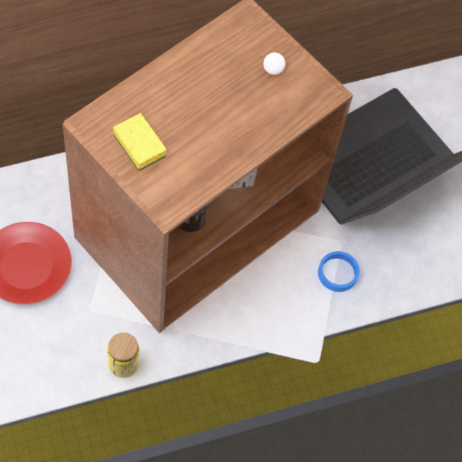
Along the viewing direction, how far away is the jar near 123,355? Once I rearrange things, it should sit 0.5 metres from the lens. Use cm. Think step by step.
True size ≈ 6.7 cm
Endpoints: (107, 355), (138, 355)
Size in pixels = 138 - 107 = 31 px
Focal length ≈ 1210 px
Depth = focal length * true size / size in pixels = 1210 * 6.7 / 31 = 261.5 cm
